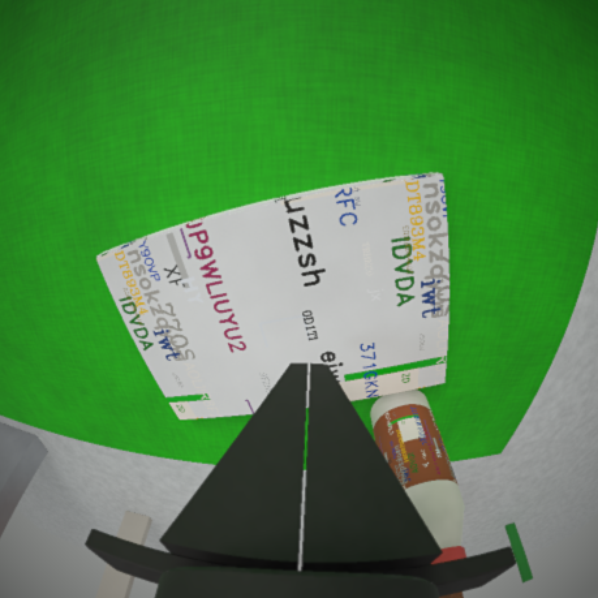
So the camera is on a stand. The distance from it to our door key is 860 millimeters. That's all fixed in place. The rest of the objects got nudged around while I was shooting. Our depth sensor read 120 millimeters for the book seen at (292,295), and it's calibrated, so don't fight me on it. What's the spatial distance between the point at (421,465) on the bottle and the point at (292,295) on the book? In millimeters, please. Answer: 87
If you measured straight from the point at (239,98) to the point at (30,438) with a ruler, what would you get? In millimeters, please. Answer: 1764
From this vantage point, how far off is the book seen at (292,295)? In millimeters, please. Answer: 120
